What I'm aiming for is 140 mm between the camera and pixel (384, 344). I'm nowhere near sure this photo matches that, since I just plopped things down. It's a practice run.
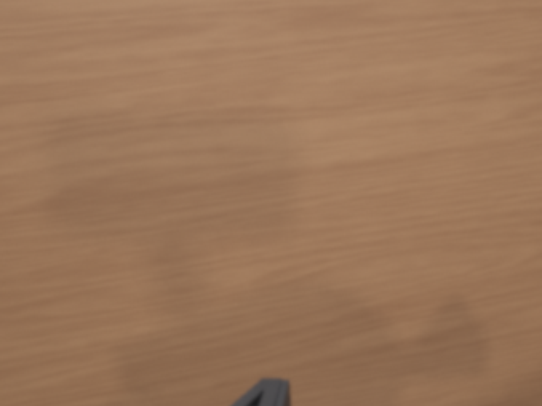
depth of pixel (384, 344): 193 mm
